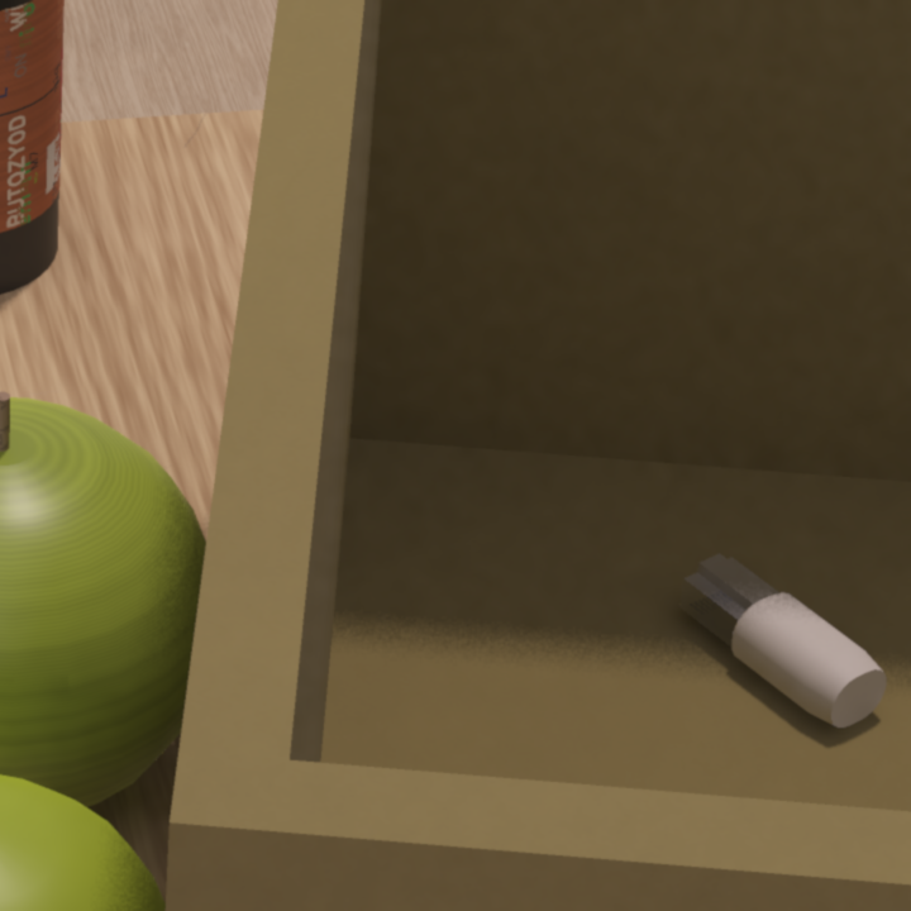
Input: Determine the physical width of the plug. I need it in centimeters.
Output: 1.4
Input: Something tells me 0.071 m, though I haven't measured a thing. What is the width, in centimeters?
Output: 1.4
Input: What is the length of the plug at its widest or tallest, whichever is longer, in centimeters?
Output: 4.1
